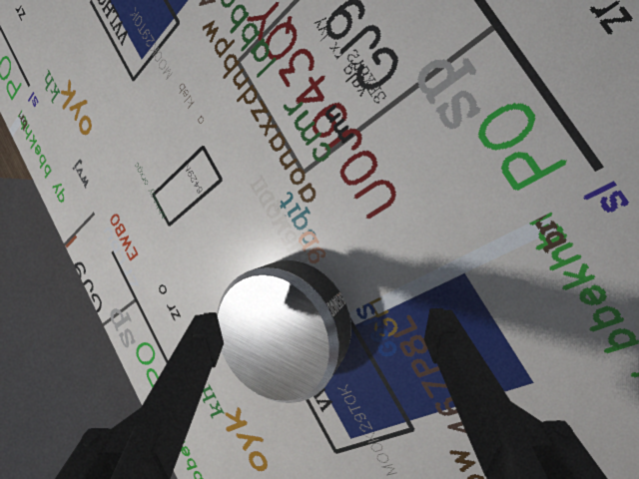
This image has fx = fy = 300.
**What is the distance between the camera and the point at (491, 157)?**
Approximately 15.7 centimetres

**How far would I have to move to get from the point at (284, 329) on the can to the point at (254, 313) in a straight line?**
Approximately 2.1 centimetres

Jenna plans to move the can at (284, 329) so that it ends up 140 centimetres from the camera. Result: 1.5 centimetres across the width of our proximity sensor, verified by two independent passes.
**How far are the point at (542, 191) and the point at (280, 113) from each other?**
Approximately 15.8 centimetres

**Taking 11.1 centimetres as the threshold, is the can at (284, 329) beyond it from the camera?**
Yep

